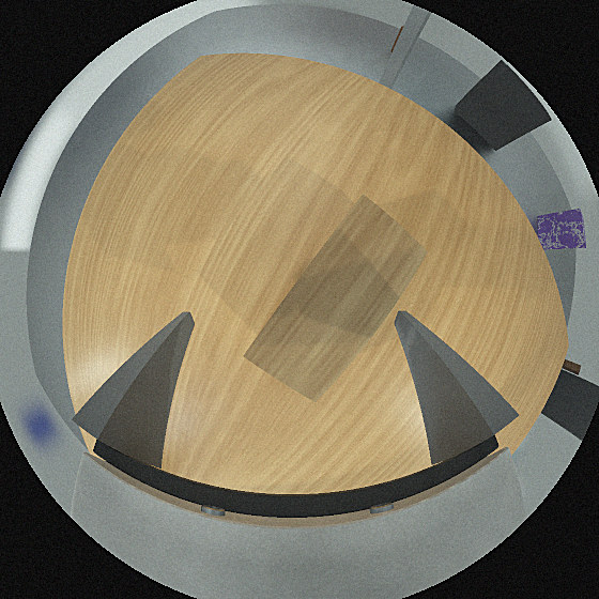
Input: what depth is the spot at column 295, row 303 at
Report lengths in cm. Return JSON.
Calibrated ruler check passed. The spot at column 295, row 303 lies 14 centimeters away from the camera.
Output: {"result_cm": 14}
